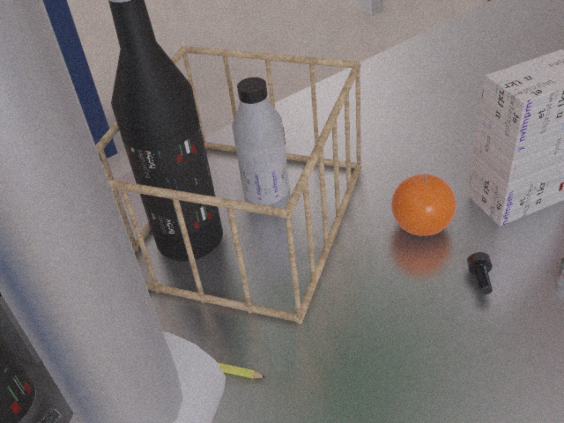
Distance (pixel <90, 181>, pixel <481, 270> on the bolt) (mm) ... 463
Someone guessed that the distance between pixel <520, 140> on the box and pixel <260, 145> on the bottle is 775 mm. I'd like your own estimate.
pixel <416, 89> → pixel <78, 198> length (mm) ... 719
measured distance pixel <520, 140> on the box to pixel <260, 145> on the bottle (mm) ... 257
